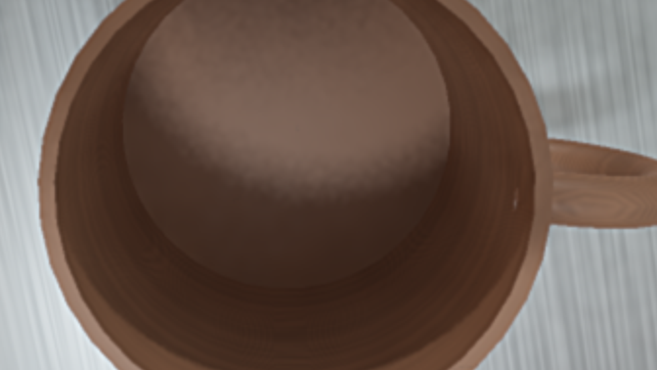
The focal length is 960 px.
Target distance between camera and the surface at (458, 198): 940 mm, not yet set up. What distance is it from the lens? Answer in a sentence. I'd say 230 mm.
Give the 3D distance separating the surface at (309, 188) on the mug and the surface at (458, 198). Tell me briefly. Just about 41 mm.
